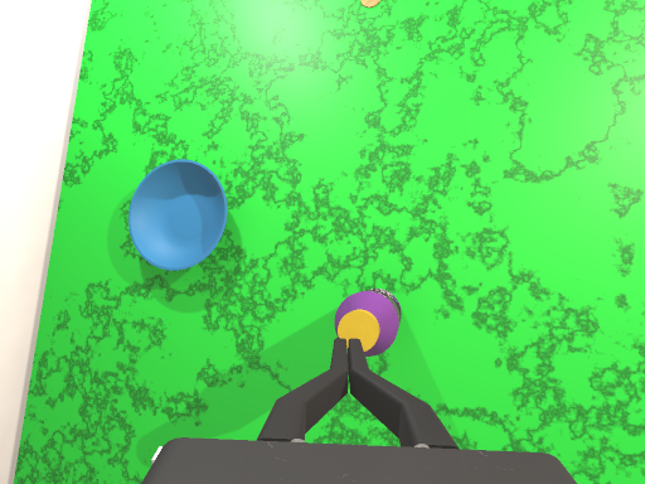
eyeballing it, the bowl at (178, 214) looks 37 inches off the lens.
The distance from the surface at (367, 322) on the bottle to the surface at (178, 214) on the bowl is 13.1 inches.
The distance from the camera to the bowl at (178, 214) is 19.4 inches.
